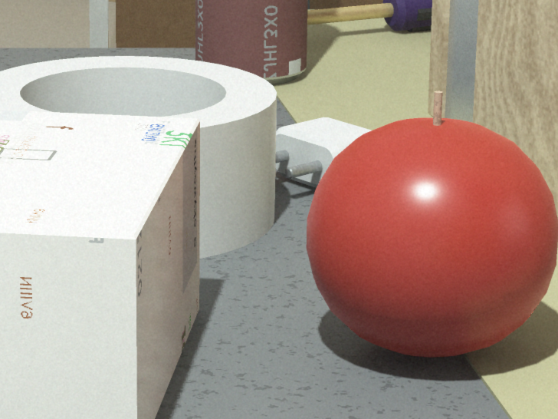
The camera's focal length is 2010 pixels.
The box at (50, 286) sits 53.4 cm from the camera.
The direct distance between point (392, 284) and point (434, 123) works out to 5.4 cm.
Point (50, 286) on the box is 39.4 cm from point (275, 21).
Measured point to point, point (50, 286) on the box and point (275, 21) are 39.4 cm apart.
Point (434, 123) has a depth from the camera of 57.7 cm.
